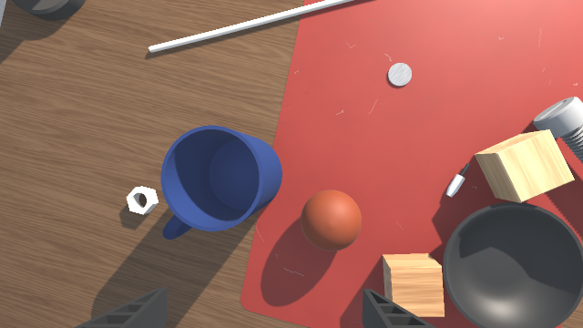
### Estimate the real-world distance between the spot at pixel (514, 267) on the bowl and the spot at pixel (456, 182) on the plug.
about 9.7 centimetres

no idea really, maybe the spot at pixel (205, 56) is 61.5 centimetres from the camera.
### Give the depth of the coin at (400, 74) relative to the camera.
about 34.1 centimetres

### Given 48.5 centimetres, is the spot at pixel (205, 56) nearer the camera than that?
yes

